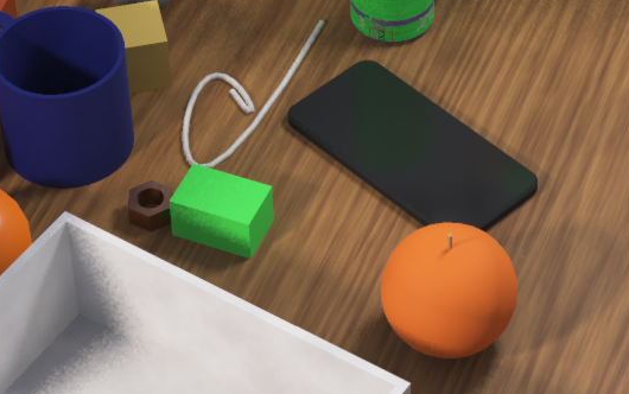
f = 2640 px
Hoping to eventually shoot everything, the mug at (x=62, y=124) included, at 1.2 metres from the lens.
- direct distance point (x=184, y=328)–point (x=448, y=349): 0.14 metres
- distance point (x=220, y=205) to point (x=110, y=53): 0.13 metres
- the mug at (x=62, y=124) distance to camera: 1.54 metres
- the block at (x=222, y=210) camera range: 1.52 metres
